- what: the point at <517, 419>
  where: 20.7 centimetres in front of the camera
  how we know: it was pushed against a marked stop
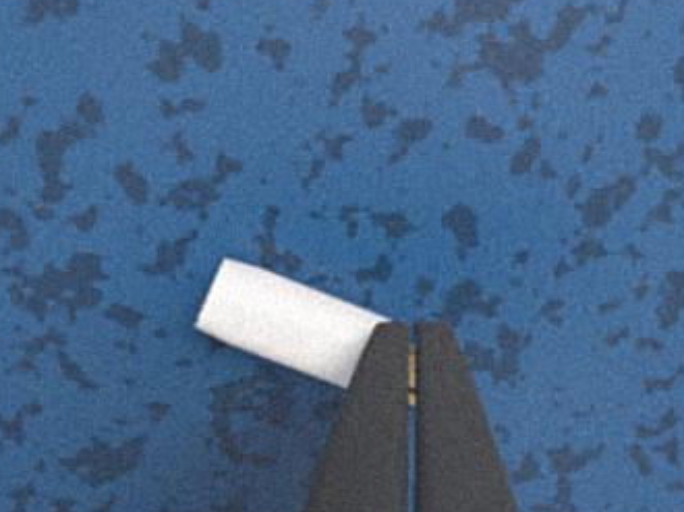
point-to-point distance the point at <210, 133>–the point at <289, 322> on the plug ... 4.2 centimetres
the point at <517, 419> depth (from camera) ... 20.7 centimetres
